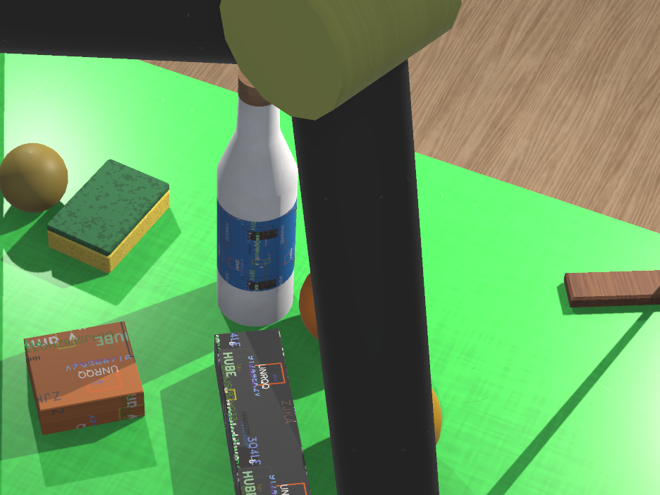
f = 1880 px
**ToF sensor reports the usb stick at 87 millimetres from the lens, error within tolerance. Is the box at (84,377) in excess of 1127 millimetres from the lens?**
Yes

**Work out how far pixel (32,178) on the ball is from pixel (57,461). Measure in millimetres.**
255 millimetres

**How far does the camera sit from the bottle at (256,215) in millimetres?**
1374 millimetres

